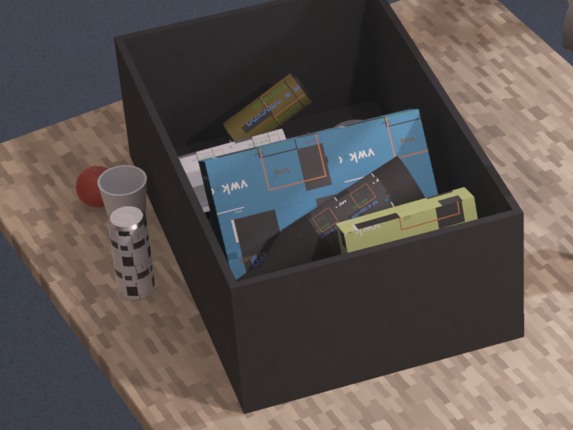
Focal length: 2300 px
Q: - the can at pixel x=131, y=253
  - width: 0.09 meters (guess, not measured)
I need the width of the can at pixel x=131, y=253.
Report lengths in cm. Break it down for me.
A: Depth ≈ 317.2 cm
Edges: (113, 256), (149, 250)
Apparent size = √((149 − 113)² + (256 − 250)²) = 36 px
Actual size = depth × apparent size ÷ focal length = 317.2 × 36 ÷ 2300 = 5.0 cm
